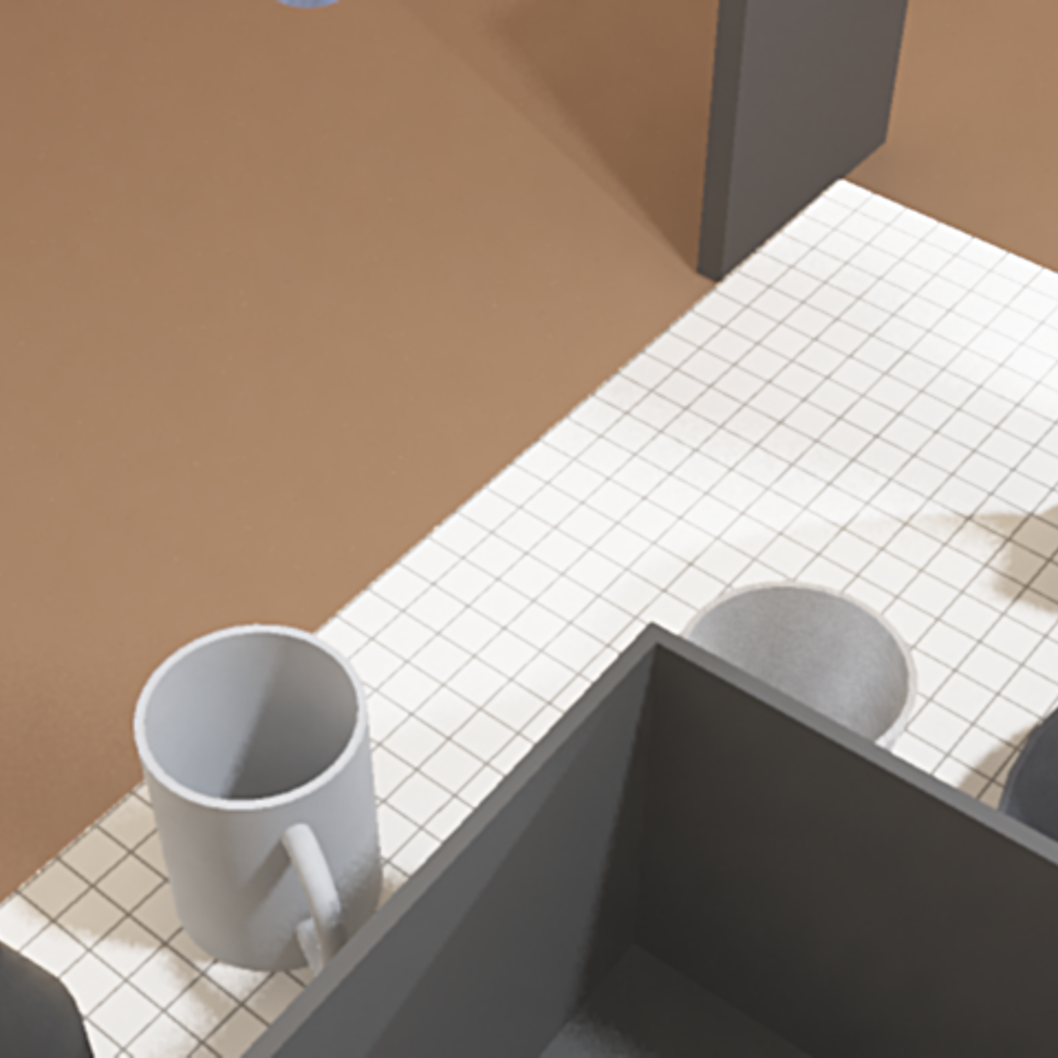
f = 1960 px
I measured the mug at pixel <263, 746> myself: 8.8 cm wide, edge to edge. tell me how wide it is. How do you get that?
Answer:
Actual span ~ 8.8 cm (given)
No estimate is needed, so the answer is 8.8 cm.
